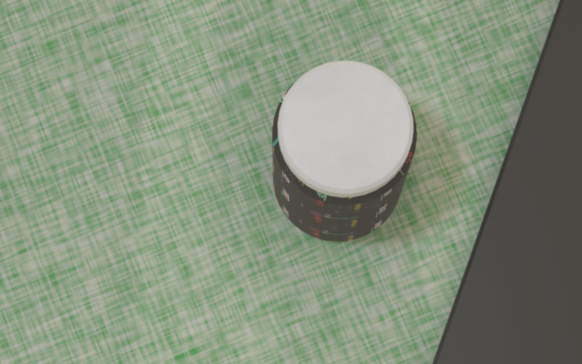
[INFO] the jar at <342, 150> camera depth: 105 cm
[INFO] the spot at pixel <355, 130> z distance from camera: 105 cm
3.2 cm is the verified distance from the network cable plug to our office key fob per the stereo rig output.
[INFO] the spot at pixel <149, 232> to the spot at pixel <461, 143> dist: 19 cm
